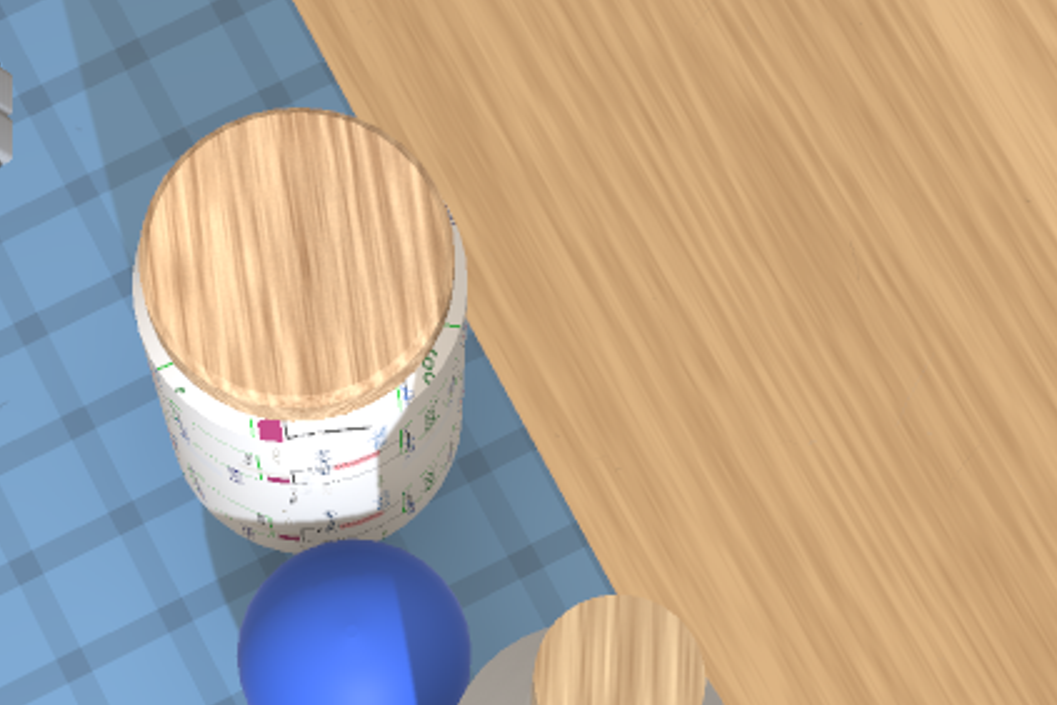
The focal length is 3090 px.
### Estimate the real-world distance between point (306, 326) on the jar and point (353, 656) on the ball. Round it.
around 9 cm

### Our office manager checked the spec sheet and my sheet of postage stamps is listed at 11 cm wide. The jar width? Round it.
around 7 cm

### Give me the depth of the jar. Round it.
around 66 cm

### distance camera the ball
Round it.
around 72 cm

